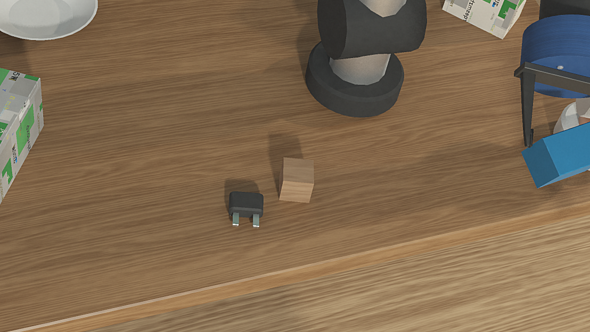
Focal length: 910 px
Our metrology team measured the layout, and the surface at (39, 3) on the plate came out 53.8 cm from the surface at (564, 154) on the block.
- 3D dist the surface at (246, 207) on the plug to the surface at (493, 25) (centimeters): 36.5
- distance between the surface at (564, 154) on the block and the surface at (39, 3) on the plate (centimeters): 53.8
